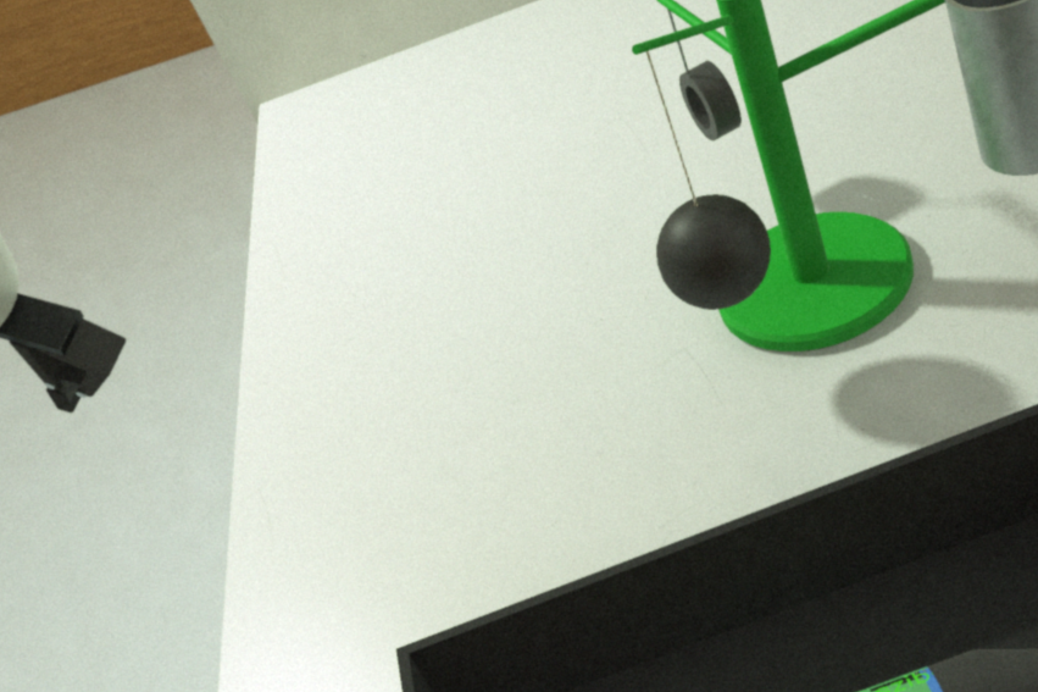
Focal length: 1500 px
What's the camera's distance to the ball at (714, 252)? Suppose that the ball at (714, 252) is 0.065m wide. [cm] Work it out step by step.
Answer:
True size = 6.5 cm, as given
Endpoints: (672, 292), (754, 211)
Size in the image = sqrt((754 - 672)**2 + (292 - 211)**2) = 115 px
Distance from the camera = focal length * true size / size in the image = 1500 * 6.5 / 115 = 84.8 cm
